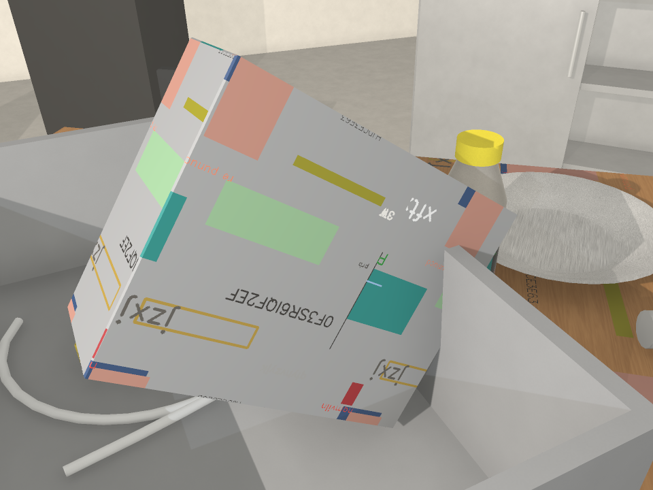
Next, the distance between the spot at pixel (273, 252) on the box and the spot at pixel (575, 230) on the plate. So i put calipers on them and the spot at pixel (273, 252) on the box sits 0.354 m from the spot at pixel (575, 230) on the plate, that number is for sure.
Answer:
The stated value is 0.354 m.
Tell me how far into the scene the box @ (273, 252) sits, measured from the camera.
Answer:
The depth is 0.244 m.
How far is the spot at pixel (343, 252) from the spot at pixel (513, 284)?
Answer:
I get 0.234 m.
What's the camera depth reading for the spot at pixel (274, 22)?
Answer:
The camera is 3.179 m from the spot at pixel (274, 22).
